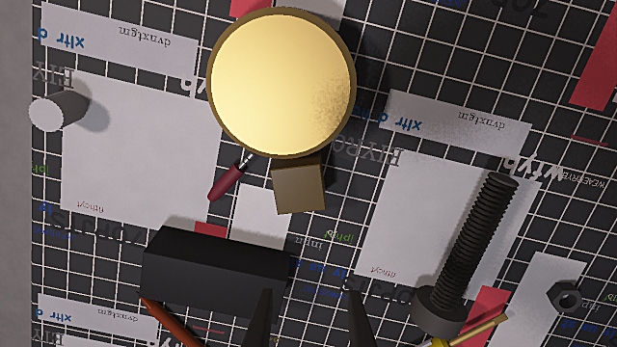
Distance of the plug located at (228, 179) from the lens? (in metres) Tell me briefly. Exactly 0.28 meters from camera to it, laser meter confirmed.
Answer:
Depth: 0.28 meters.
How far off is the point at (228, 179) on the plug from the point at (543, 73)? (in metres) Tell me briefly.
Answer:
It comes to 0.206 meters.
